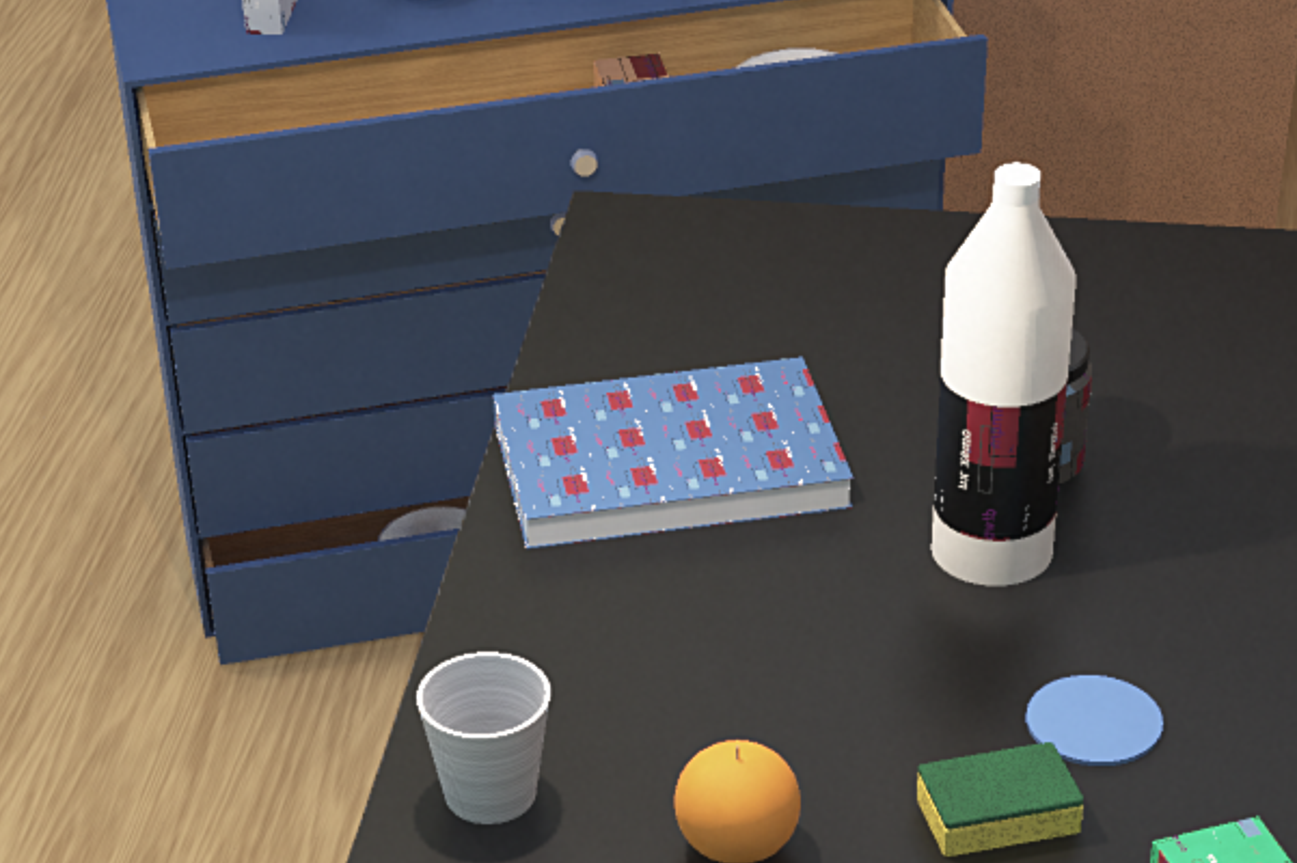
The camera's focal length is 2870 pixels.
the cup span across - 0.08 m
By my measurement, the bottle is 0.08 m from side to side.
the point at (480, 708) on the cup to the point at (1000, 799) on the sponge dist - 0.32 m
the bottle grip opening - 0.08 m
